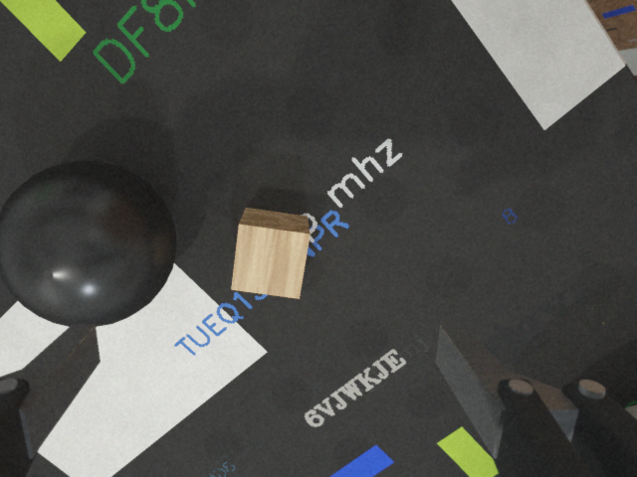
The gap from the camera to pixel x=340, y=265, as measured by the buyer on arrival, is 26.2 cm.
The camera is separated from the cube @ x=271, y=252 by 21.9 cm.
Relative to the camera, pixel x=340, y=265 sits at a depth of 26.2 cm.
